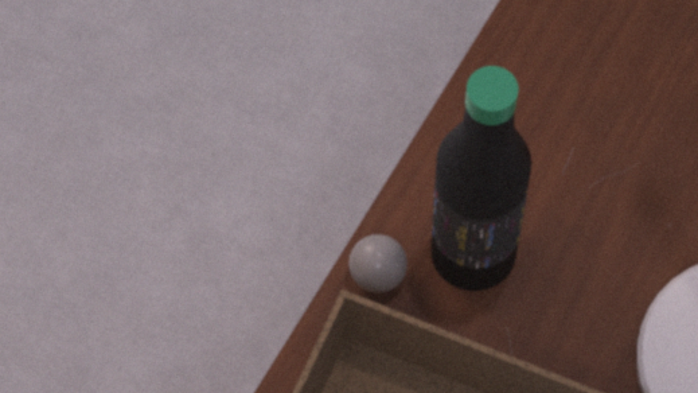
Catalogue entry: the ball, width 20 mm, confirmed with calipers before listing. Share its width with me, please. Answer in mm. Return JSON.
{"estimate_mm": 20}
